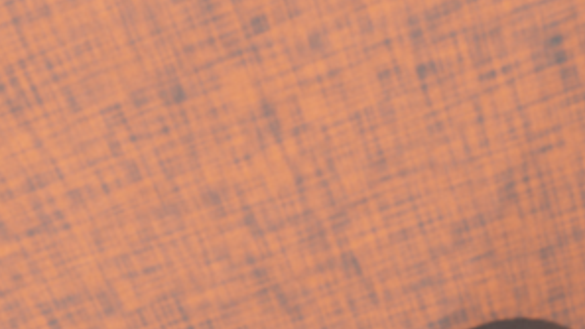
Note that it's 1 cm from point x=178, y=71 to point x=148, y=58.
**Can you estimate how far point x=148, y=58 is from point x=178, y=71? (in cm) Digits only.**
1

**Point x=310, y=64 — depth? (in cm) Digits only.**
31.1

